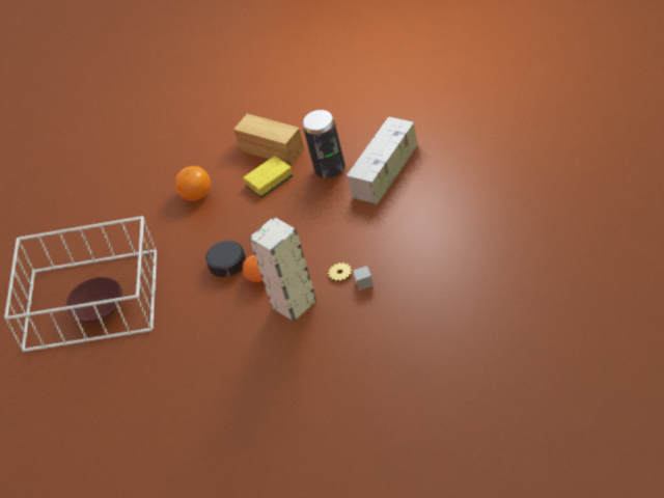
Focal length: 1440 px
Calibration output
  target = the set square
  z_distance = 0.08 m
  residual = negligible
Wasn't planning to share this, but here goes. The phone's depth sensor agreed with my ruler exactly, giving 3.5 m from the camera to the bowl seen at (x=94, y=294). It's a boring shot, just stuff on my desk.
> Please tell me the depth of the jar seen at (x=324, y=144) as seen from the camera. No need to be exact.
3.6 m.
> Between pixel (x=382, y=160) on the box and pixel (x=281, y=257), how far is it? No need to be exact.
0.5 m.
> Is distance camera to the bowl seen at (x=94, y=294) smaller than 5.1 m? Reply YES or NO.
YES.
